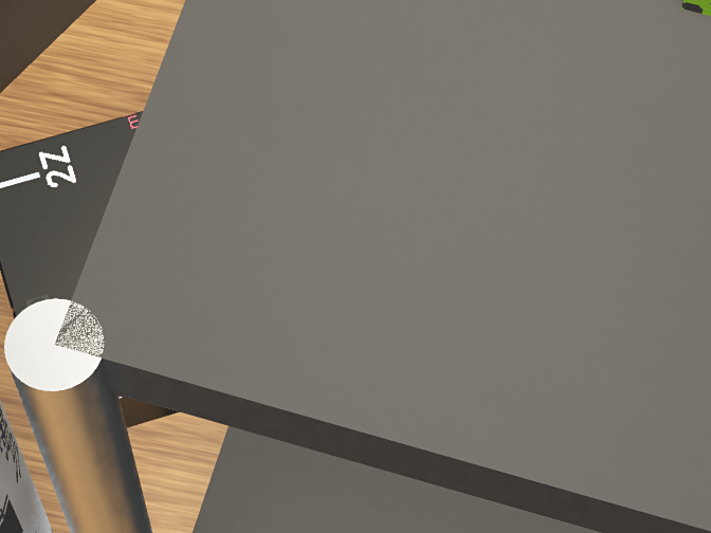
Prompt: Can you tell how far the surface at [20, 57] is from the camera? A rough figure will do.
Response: ~25 inches

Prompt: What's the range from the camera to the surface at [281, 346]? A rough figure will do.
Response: ~10 inches

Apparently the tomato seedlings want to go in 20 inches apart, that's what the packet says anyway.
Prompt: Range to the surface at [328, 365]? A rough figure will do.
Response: ~10 inches

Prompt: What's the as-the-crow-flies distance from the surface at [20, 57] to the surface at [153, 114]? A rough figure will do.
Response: ~15 inches

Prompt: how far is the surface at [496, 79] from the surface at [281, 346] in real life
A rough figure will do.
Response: ~2 inches

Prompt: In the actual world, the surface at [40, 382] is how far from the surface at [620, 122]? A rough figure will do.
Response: ~3 inches

